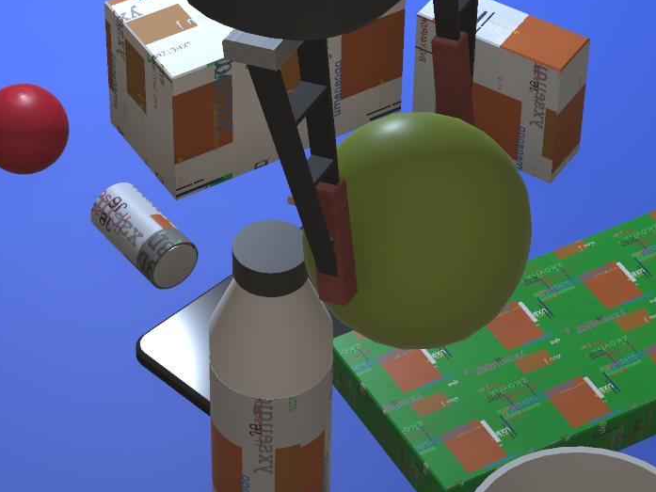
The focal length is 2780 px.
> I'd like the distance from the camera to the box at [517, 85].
Seen from the camera, the box at [517, 85] lies at a depth of 1292 mm.
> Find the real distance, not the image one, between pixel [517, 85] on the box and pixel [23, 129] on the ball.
The distance from pixel [517, 85] on the box to pixel [23, 129] on the ball is 230 mm.
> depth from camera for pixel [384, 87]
The depth of pixel [384, 87] is 1339 mm.
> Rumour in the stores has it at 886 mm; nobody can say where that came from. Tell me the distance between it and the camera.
Measured from the camera, pixel [384, 87] is 1339 mm away.
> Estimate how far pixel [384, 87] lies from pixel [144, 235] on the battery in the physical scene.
A string stretched from pixel [144, 235] on the battery to pixel [384, 87] would measure 155 mm.
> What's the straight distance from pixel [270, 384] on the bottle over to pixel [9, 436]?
The vector from pixel [270, 384] on the bottle to pixel [9, 436] has a length of 160 mm.
